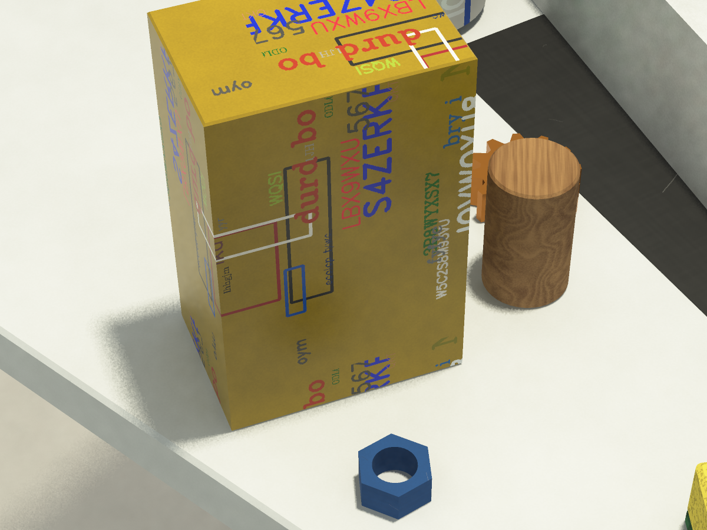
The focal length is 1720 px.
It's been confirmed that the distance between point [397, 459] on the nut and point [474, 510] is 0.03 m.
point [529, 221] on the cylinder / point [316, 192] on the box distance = 0.1 m
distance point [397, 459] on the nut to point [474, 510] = 0.03 m
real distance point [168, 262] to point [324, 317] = 0.1 m
